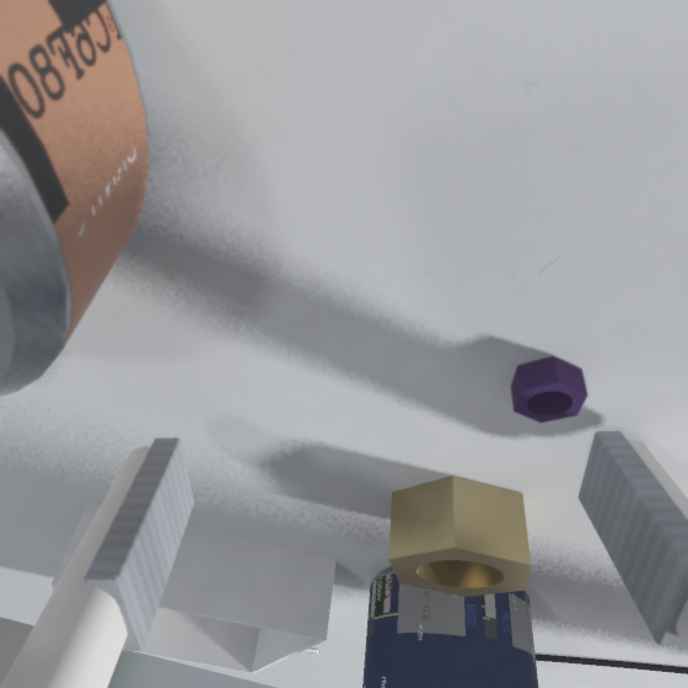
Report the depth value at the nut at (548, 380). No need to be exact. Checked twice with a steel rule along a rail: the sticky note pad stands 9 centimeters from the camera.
Seen from the camera, the nut at (548, 380) lies at a depth of 10 centimeters.
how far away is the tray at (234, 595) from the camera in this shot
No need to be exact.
The distance between the lens and the tray at (234, 595) is 20 centimeters.
